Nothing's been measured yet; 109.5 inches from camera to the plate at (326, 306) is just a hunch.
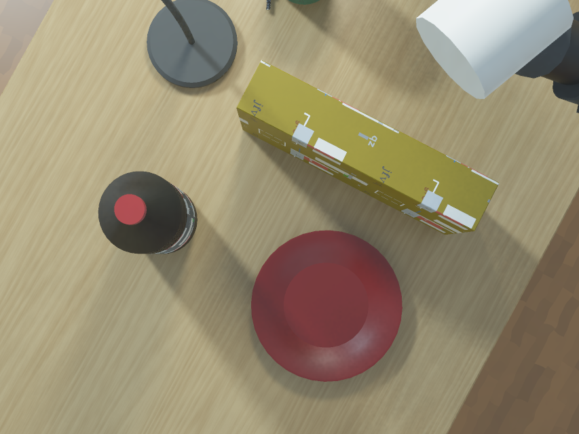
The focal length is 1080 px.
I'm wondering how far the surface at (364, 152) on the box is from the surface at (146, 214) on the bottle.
Straight line: 9.8 inches.
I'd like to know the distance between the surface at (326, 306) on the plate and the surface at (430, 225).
About 6.5 inches.
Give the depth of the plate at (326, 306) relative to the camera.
Depth: 54.1 inches.
